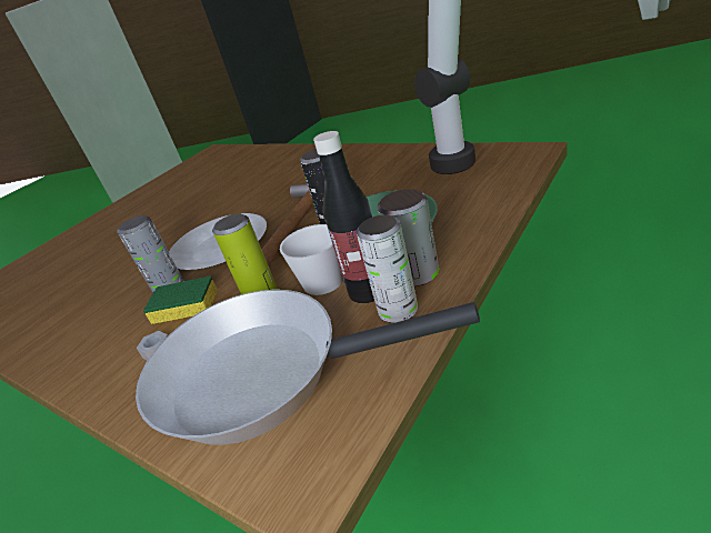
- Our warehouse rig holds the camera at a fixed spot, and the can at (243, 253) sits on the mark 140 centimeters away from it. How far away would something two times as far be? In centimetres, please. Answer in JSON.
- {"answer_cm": 280}
